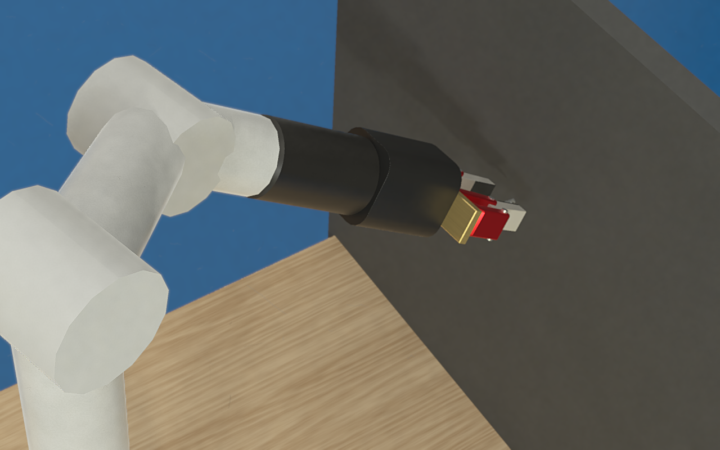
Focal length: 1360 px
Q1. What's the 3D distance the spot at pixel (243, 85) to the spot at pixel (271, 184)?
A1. 2047 mm.

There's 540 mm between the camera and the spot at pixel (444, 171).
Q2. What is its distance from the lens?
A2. 540 mm.

